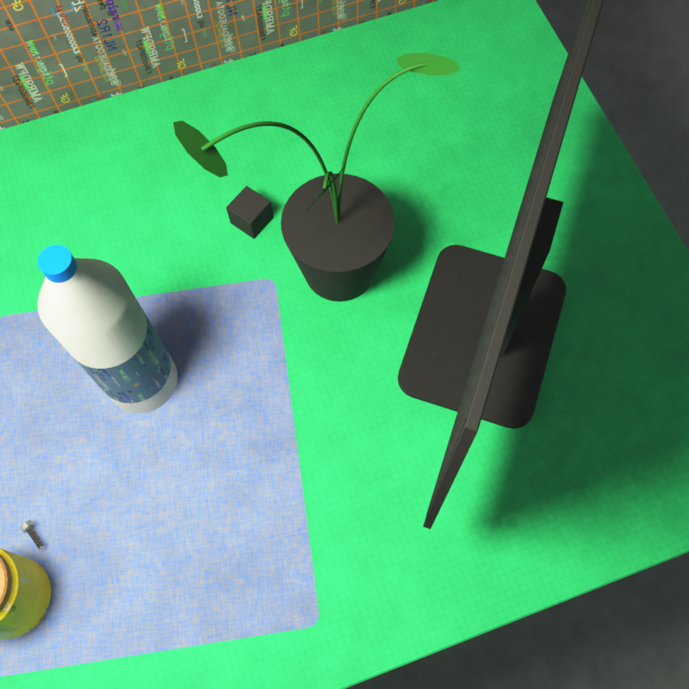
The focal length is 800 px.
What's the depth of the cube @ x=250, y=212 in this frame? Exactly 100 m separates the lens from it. About 104 cm, going by the photo. Is 100 m a typo?
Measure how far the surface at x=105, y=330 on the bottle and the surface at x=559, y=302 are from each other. Roughly 56.2 cm
